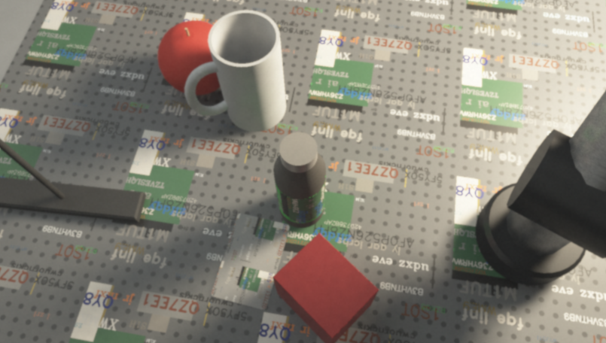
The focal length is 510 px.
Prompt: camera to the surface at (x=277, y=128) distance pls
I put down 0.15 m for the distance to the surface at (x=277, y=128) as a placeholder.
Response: roughly 0.555 m

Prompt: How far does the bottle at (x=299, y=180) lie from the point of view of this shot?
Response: roughly 0.416 m

